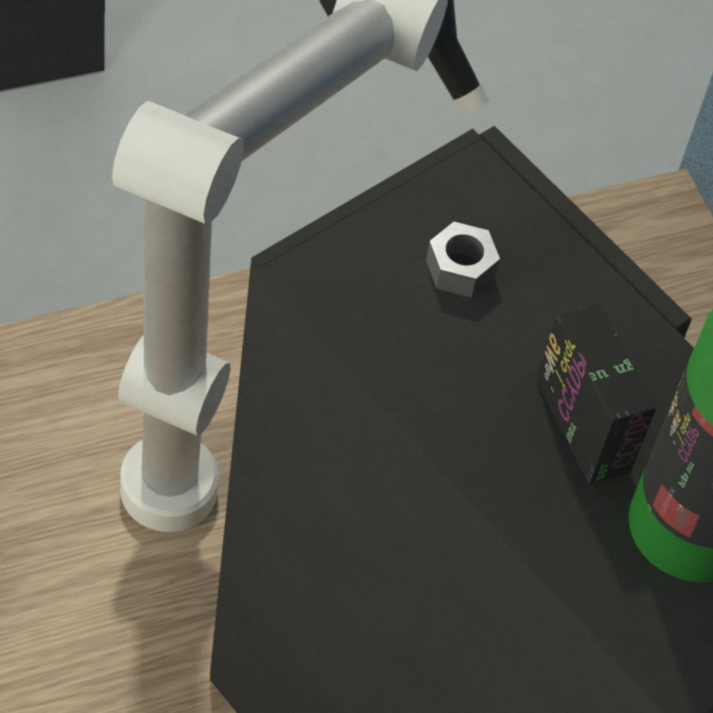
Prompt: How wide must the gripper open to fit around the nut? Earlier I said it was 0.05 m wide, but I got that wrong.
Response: 0.04 m.

